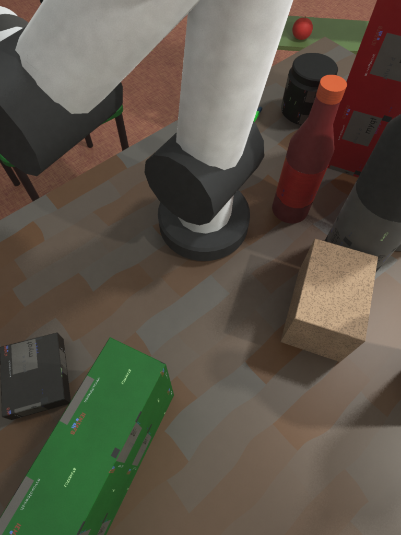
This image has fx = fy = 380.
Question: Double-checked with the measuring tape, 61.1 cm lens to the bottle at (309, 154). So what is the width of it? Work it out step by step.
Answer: Distance ≈ 61.1 cm (from the question)
Edge pixels: (290, 140), (331, 157)
Apparent size = sqrt((331 - 290)^2 + (157 - 140)^2) = 44 px
Real size = distance * apparent size / focal length = 61.1 * 44 / 380 = 7.1 cm
